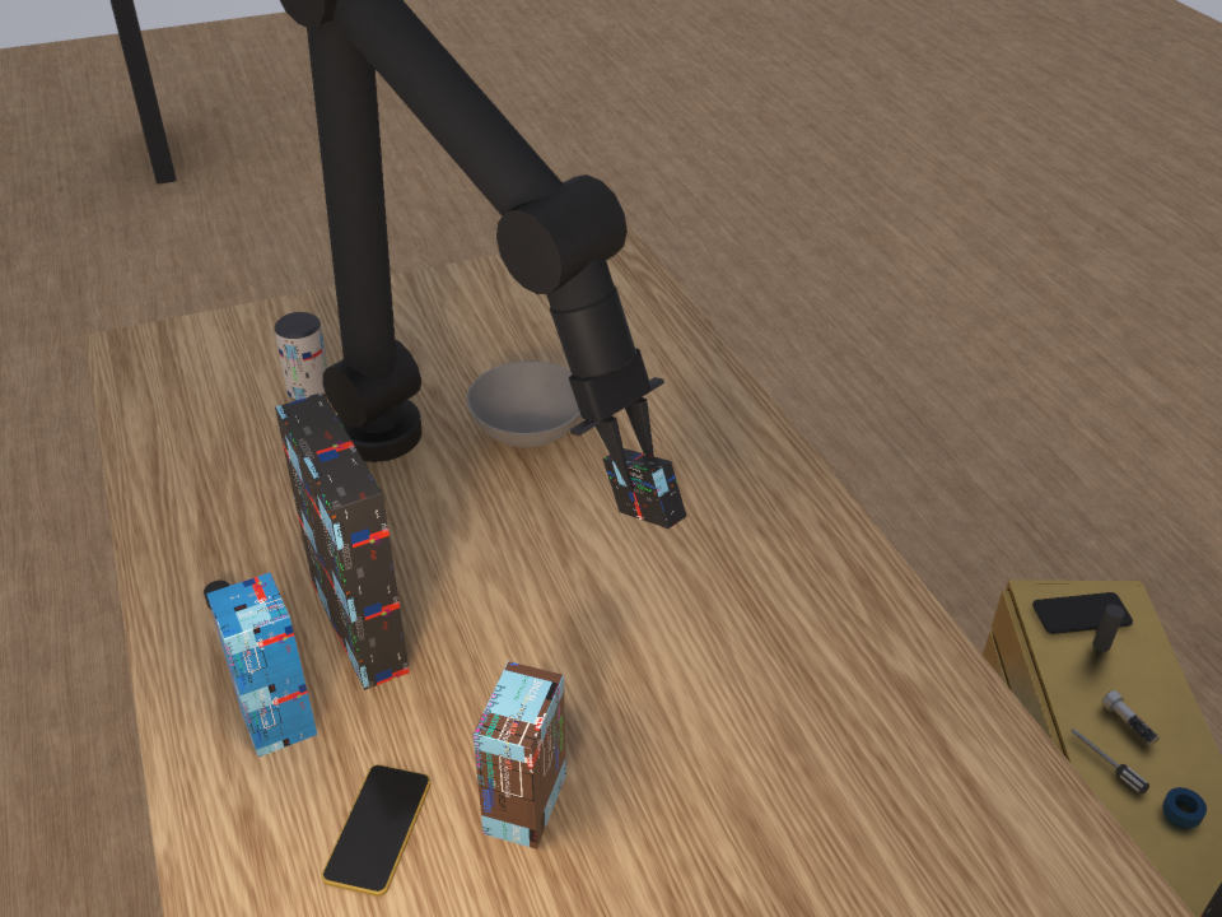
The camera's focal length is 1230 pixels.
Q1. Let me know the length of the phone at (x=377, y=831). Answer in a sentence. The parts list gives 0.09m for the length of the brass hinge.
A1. Along its longest axis, the phone at (x=377, y=831) measures 0.14m.

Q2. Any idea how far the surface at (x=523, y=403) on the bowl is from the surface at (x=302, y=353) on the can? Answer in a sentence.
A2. The distance from the surface at (x=523, y=403) on the bowl to the surface at (x=302, y=353) on the can is 0.33m.

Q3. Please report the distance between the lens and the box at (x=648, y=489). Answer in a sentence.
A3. Along the camera's viewing axis, the box at (x=648, y=489) is 1.37m out.

